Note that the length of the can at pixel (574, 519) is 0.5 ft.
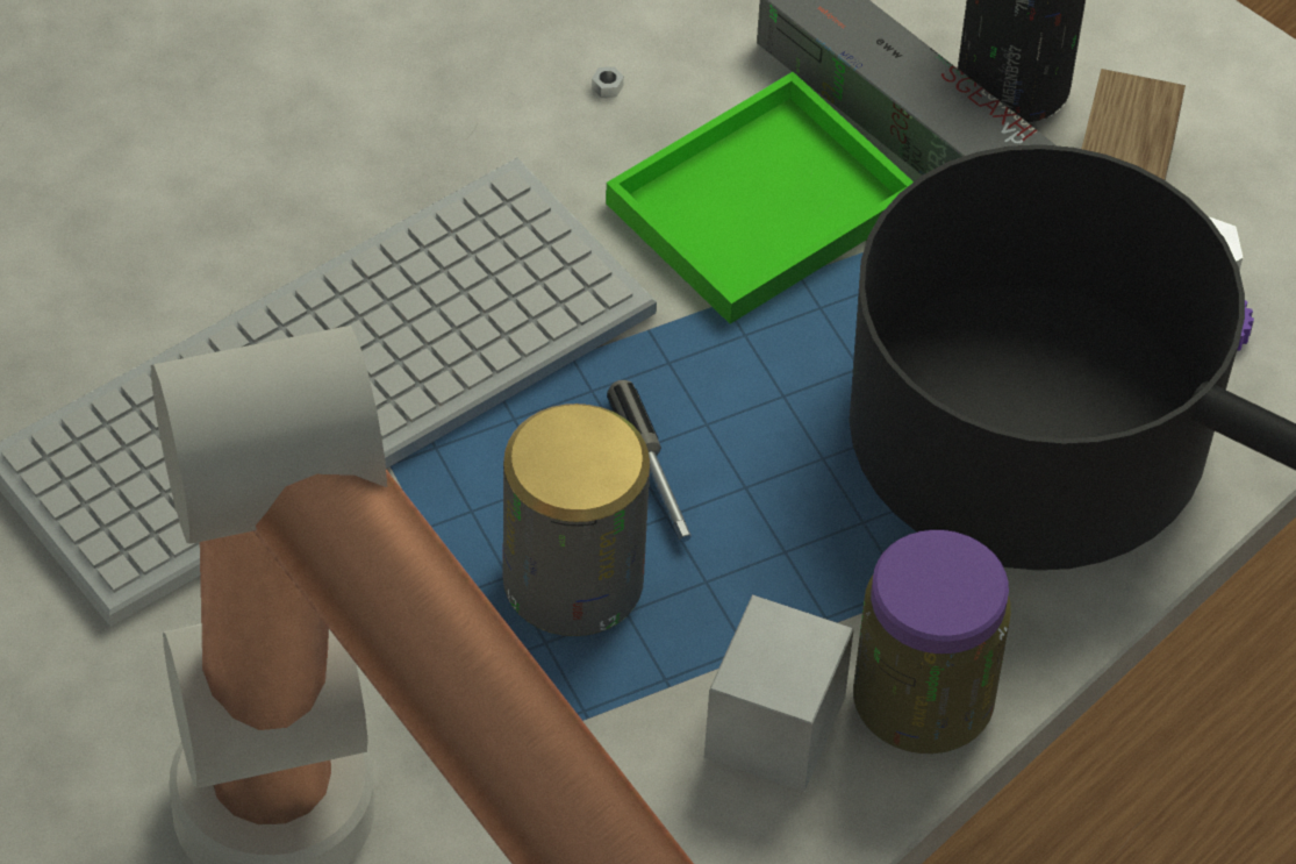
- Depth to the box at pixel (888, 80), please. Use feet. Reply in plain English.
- That's 9.3 ft.
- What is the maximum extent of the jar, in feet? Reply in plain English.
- It's 0.5 ft long.
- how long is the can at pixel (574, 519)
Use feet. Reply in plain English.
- I'll go with the given 0.5 ft.
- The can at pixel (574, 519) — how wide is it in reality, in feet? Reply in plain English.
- 0.3 ft
